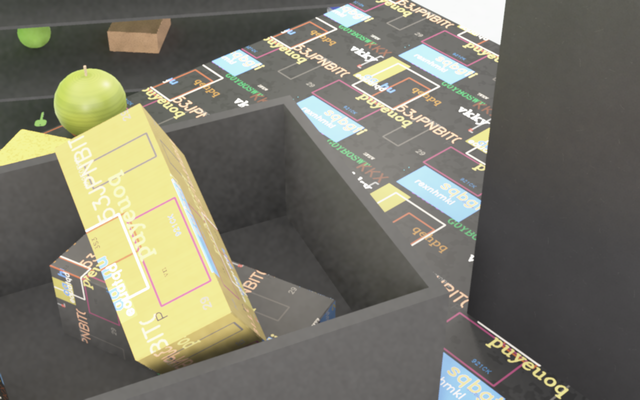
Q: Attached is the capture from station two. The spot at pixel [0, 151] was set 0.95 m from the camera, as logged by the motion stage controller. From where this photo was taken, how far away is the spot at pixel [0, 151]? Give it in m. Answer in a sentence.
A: I'll go with the given 0.95 m.
